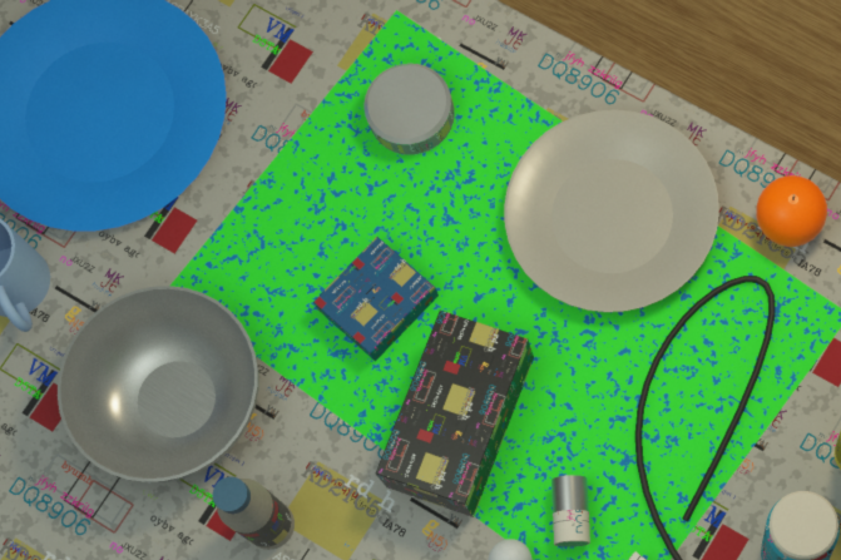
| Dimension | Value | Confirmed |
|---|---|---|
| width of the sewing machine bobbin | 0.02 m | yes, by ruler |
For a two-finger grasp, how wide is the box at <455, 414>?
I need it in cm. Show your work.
Distance ≈ 159.8 cm
Edge pixels: (406, 394), (505, 431)
Size in the image = √((505 − 406)² + (431 − 394)²) = 106 px
Focal length ≈ 1750 px
True size = distance × size in the image / focal length = 159.8 × 106 / 1750 = 9.7 cm
